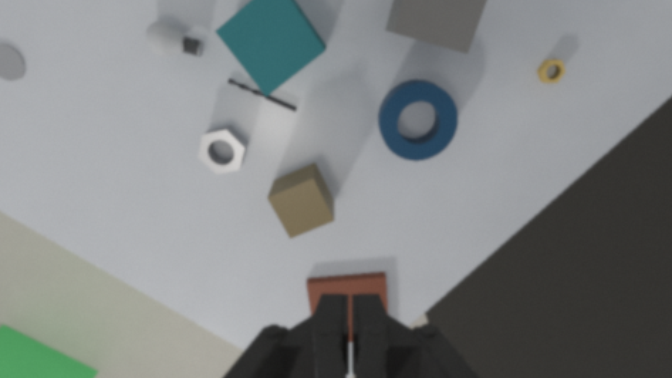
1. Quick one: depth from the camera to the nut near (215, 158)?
332 millimetres
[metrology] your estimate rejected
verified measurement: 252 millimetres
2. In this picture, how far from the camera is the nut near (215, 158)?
252 millimetres
